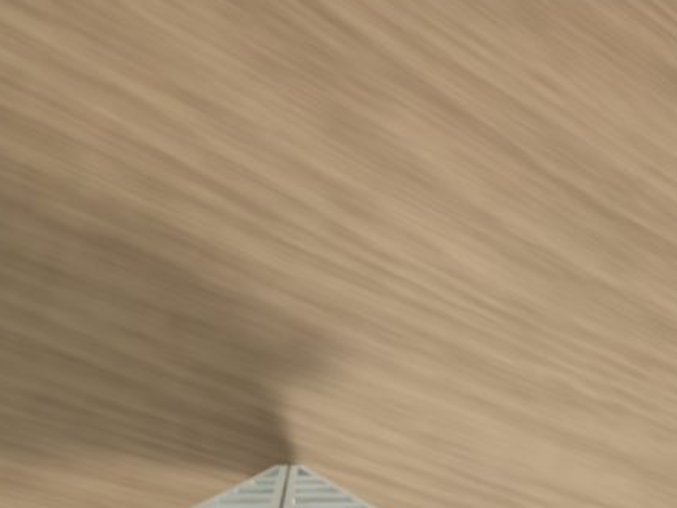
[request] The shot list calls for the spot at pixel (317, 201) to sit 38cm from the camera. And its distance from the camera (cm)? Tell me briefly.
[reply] The depth is 14.3cm.
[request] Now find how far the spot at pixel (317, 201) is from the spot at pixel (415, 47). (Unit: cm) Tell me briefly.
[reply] Roughly 5.8cm in a straight line.
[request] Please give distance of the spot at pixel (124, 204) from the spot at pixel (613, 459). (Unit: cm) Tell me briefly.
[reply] Around 20.8cm.
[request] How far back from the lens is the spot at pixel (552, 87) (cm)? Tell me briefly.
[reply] 16.3cm, roughly.
